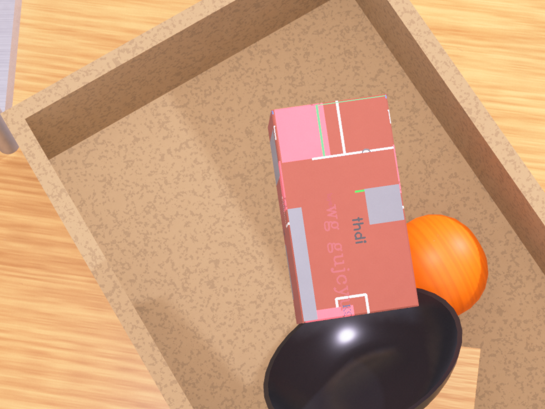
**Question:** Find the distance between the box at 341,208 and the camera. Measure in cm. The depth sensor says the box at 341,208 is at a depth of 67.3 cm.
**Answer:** That's 67.3 cm.

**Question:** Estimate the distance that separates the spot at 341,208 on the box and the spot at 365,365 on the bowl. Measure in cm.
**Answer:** I get 8.9 cm.

